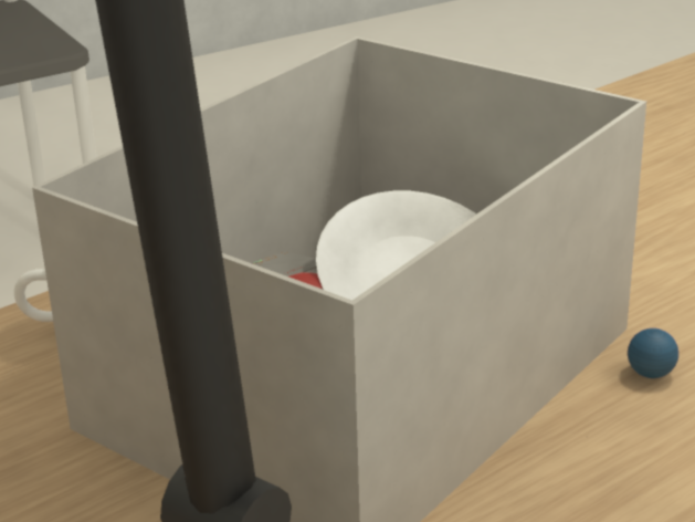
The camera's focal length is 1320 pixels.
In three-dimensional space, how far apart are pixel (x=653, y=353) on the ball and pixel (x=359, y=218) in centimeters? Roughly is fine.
Approximately 28 cm
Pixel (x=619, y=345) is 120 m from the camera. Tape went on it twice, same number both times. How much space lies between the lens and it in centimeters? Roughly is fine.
It looks closer to 117 cm, so I'd double-check that 120 m.
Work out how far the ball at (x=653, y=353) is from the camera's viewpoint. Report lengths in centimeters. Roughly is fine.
Approximately 110 cm
